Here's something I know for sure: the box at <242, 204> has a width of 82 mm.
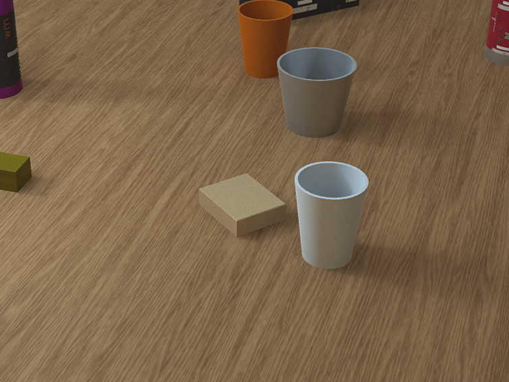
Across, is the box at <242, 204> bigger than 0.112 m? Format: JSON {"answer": false}
